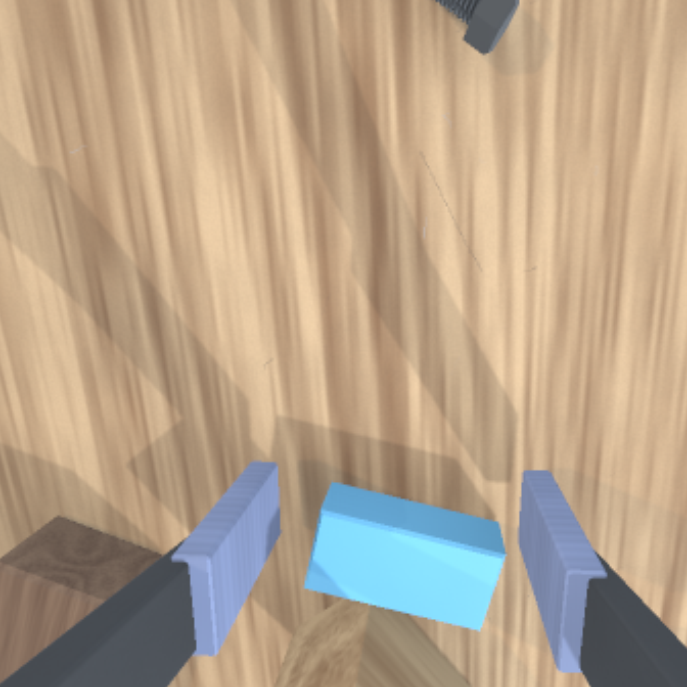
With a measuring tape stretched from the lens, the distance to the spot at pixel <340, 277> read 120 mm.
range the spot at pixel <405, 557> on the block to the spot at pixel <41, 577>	103 mm
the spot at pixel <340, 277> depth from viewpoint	120 mm
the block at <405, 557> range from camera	120 mm
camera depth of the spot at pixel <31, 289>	142 mm
